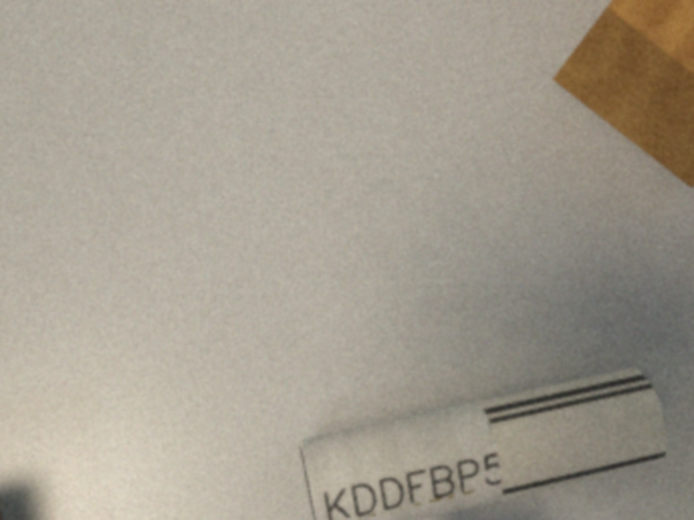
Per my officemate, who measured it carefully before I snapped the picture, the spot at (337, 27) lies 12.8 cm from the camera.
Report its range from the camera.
12.8 cm.
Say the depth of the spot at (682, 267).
Around 12.5 cm.
